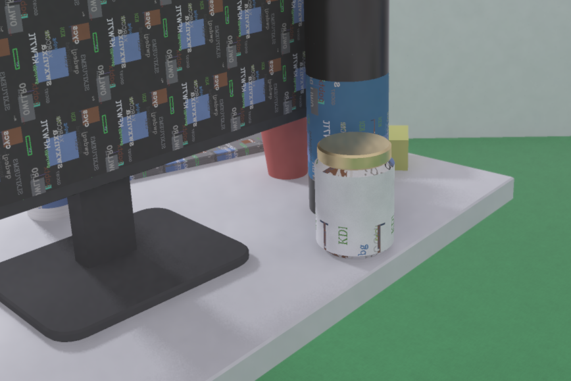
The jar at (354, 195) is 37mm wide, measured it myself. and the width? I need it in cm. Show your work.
Real span ≈ 3.7 cm (given)
So the width is 3.7 cm.
